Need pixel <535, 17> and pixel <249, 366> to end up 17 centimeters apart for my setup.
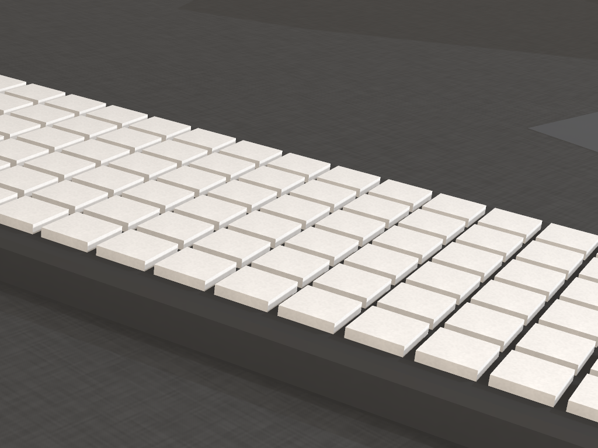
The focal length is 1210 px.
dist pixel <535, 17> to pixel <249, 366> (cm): 54.9
